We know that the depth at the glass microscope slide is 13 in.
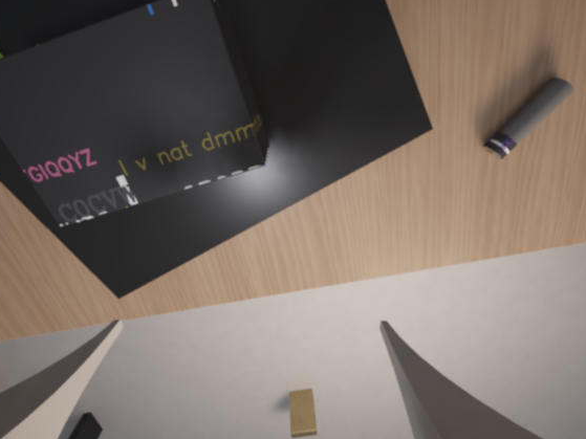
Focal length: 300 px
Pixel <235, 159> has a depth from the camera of 7.2 in.
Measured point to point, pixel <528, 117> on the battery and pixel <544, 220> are 4.5 in apart.
